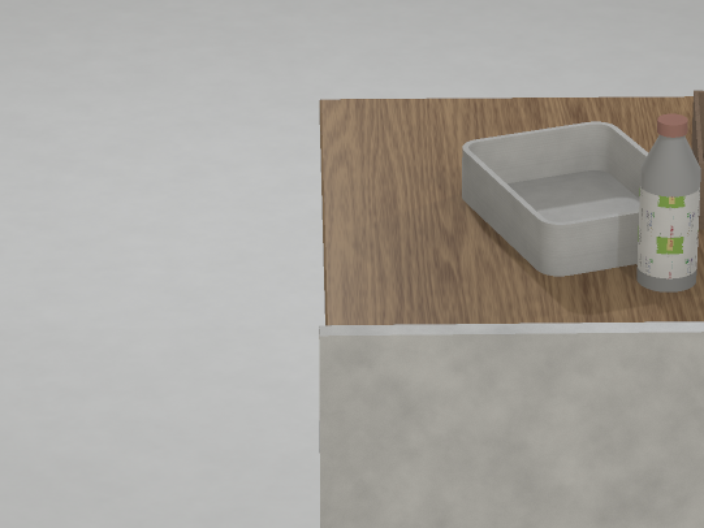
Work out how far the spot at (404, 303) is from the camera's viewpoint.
3.49 m
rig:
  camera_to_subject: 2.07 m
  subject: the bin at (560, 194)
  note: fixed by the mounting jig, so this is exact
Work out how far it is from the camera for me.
2.07 m
